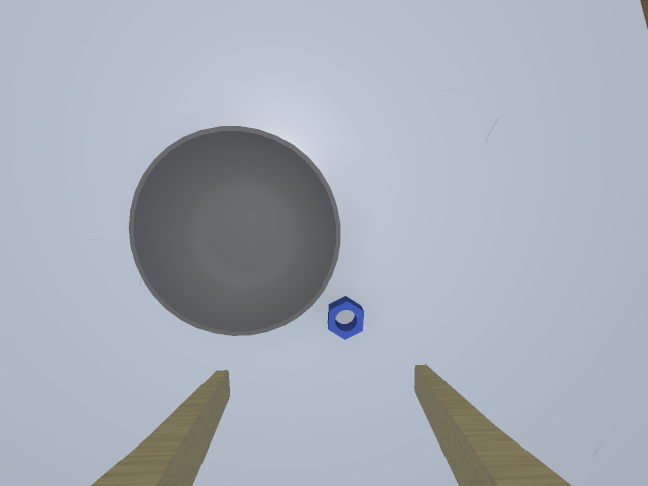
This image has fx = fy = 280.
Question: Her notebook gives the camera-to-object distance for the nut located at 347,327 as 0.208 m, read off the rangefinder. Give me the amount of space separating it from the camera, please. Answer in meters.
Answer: 0.208 m

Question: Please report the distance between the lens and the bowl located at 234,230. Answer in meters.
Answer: 0.202 m

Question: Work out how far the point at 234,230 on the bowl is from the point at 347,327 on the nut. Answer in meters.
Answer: 0.111 m

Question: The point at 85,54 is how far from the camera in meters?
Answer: 0.191 m

